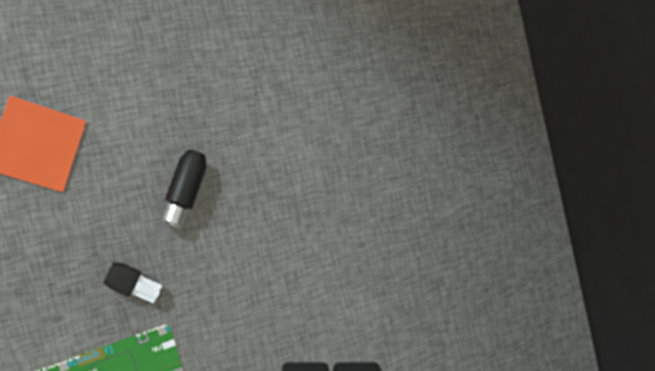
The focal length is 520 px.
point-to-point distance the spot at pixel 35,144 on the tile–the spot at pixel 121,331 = 0.12 m
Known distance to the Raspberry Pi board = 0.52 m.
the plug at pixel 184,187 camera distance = 0.3 m
